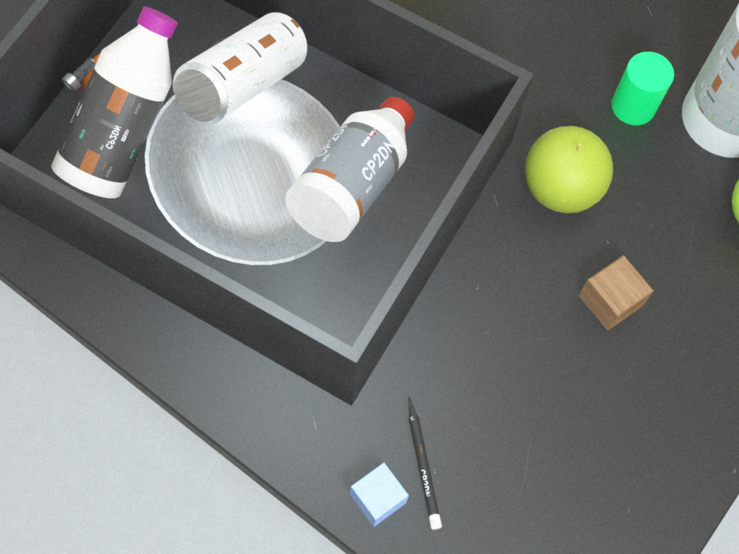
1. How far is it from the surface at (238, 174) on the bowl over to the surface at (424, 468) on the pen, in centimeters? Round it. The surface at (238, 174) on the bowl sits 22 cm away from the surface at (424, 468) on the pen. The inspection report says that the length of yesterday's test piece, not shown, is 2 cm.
22 cm.
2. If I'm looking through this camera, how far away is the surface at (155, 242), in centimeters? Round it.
66 cm.
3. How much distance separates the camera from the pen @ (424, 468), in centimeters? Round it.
70 cm.
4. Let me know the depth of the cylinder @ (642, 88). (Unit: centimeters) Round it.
77 cm.
